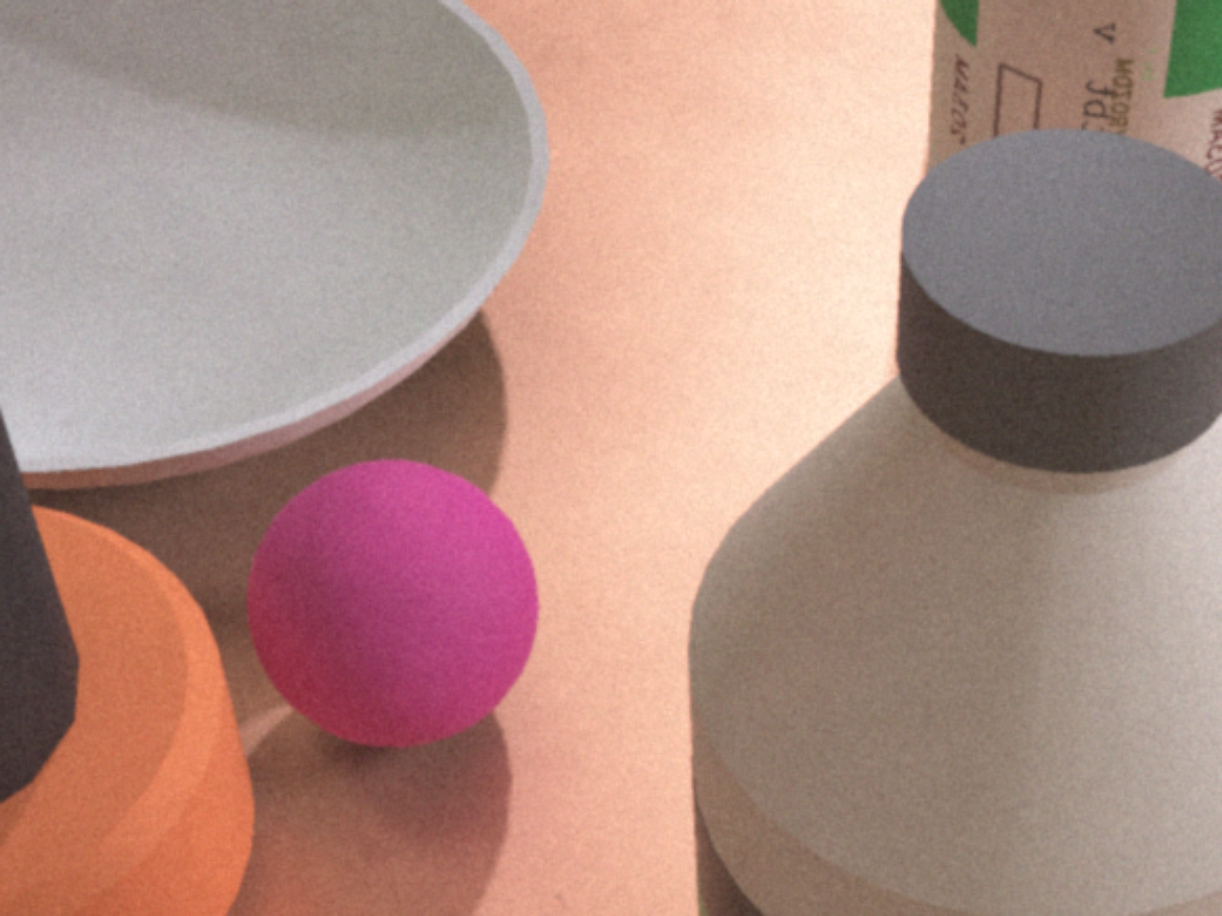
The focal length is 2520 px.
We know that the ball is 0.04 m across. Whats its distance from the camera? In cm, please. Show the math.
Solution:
Real size = 4.0 cm, as given
Opposite edges: (246, 602), (537, 602)
Size in pixels = 537 − 246 = 291 px
Distance from the camera = focal length × real size ÷ size in pixels = 2520 × 4.0 ÷ 291 = 34.6 cm
